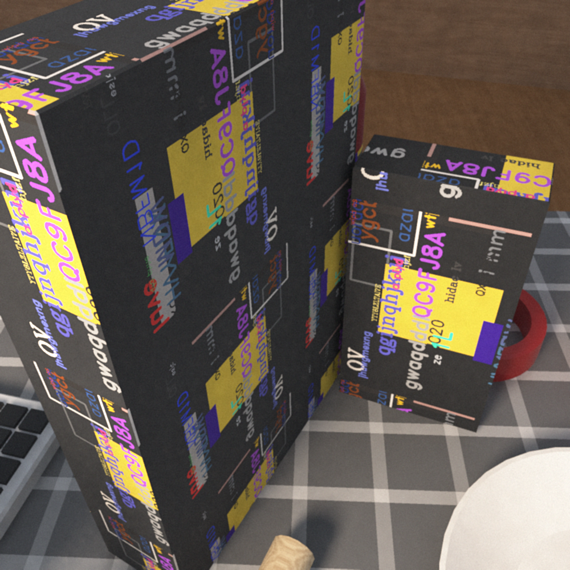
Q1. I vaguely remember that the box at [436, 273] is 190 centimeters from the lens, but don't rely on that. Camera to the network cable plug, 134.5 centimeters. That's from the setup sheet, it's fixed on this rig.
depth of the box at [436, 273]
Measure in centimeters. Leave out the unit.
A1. 33.3

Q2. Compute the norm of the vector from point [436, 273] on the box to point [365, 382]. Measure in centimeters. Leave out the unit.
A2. 11.4

